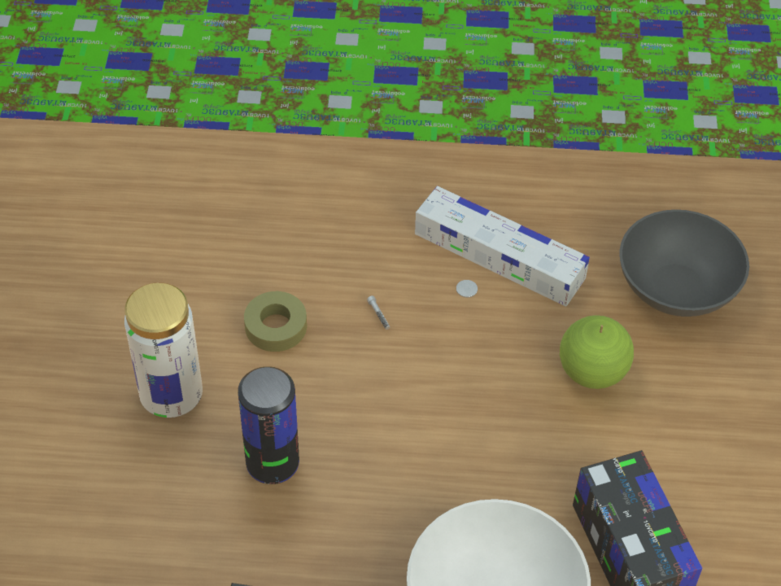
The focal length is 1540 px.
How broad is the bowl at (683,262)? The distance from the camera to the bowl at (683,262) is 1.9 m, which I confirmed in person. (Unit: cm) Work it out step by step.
Depth ≈ 190.0 cm (your figure)
Edge pixels: (621, 262), (748, 262)
Size in the image = 748 - 621 = 127 px
Real size = depth × size in the image / focal length = 190.0 × 127 / 1540 = 15.7 cm
